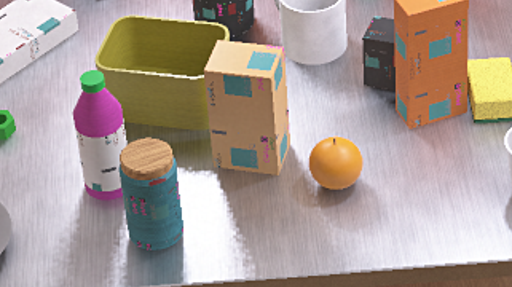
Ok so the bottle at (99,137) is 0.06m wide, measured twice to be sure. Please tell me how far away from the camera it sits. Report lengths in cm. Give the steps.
Actual size ~ 6.0 cm (as stated)
Edges: (76, 138), (124, 131)
Size in the image = sqrt((124 - 76)**2 + (138 - 131)**2) = 49 px
Focal length ~ 1690 px
Depth = focal length * actual size / size in the image = 1690 * 6.0 / 49 = 206.9 cm
